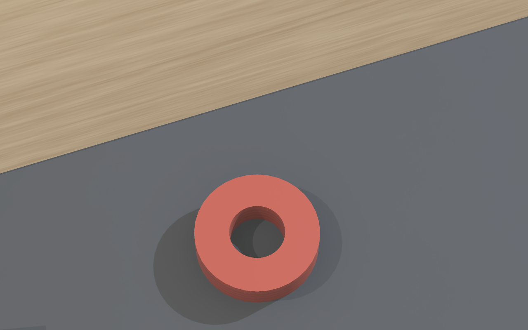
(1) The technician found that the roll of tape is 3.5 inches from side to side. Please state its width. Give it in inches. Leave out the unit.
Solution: 3.5
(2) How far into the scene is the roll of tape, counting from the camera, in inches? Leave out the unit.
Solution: 35.8
